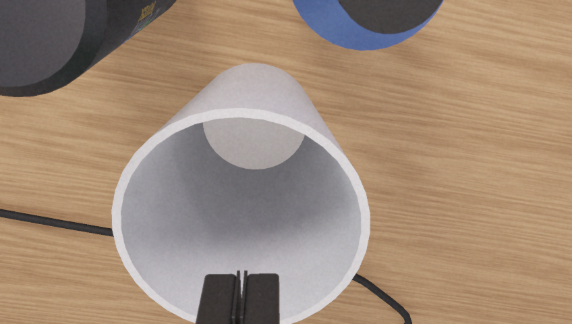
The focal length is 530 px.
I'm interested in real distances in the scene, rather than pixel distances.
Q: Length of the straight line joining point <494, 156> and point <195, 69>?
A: 0.169 m
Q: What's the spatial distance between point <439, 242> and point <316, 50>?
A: 0.137 m
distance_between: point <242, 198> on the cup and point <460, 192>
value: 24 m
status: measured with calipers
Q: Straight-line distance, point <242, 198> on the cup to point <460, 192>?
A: I think there's been a mix-up: it looks like 0.127 m, not 24 m.
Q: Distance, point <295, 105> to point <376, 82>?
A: 0.099 m
